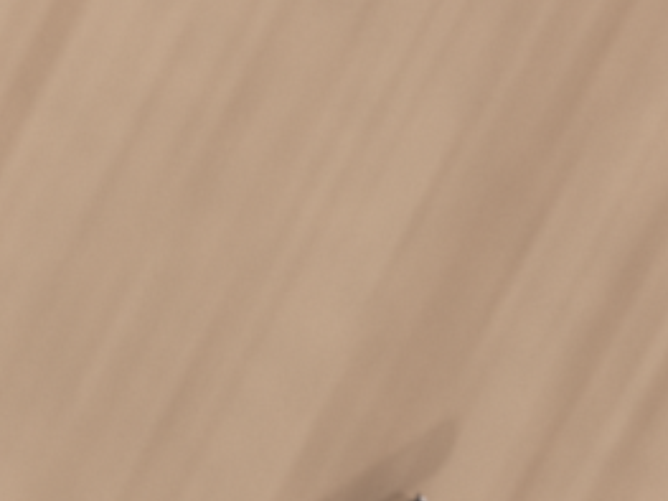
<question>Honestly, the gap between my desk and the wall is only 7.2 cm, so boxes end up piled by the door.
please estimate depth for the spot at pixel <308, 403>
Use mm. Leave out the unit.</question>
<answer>127</answer>
